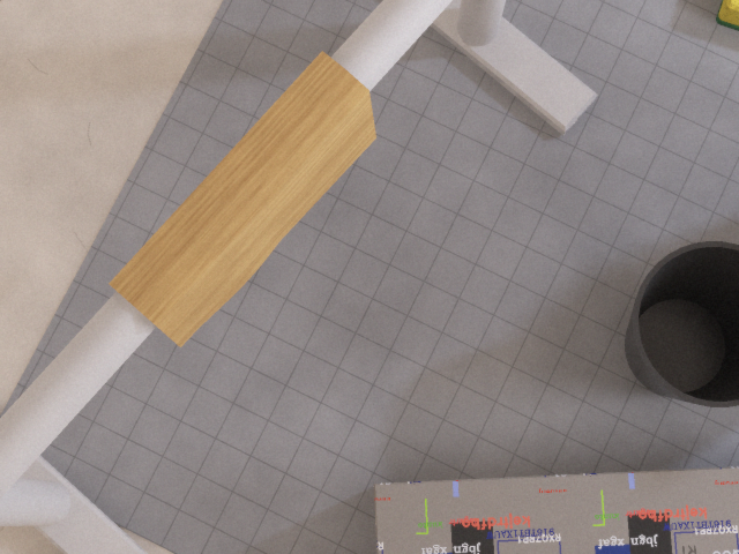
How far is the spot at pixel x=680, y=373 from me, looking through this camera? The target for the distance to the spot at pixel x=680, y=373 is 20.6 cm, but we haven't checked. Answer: 79.1 cm.
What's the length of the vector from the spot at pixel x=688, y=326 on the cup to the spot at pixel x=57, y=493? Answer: 36.5 cm.
